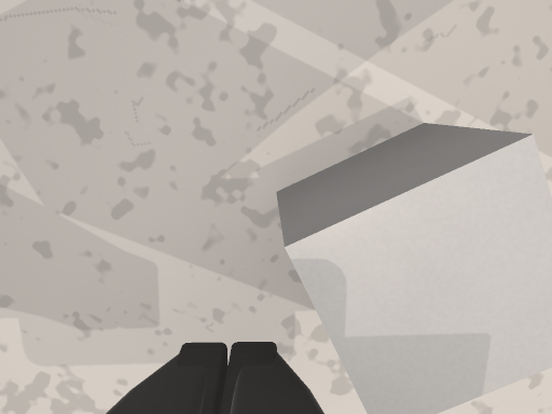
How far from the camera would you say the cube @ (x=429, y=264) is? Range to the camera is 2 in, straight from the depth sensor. 2 in
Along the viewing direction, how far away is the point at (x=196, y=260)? 3 in
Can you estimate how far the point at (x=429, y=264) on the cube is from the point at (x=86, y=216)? 3 in
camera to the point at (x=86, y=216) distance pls 3 in
